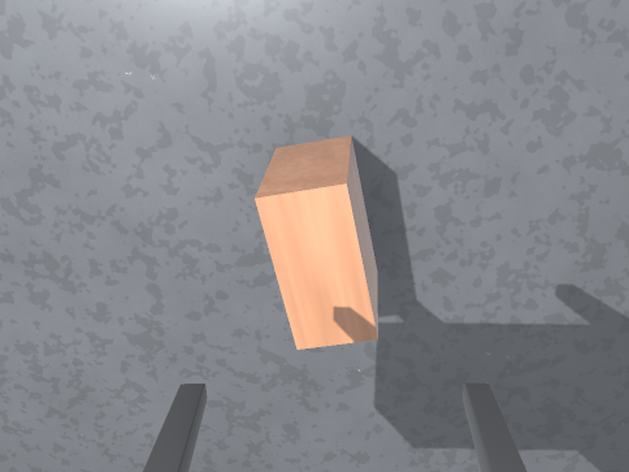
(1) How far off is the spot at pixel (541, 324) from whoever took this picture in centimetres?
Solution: 33
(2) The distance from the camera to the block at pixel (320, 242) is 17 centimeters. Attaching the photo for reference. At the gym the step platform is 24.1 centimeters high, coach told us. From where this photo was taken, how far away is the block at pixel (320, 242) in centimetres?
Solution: 17
